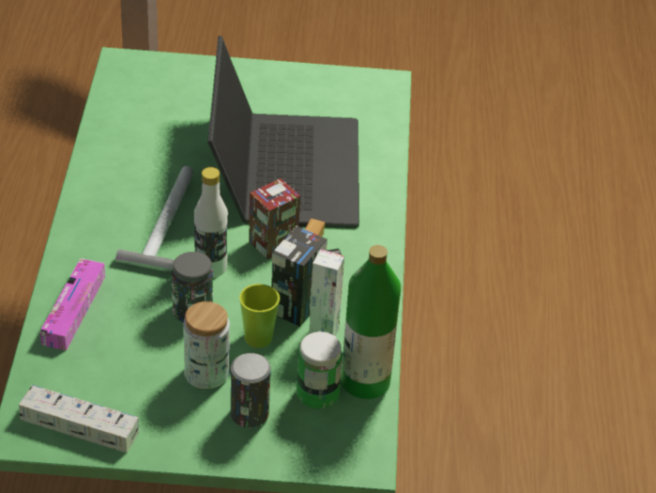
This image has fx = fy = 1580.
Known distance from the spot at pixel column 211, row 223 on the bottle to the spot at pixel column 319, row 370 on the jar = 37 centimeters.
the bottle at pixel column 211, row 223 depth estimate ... 281 centimeters.
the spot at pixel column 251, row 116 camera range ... 322 centimeters.
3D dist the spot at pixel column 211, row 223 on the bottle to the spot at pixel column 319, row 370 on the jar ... 37 centimeters.
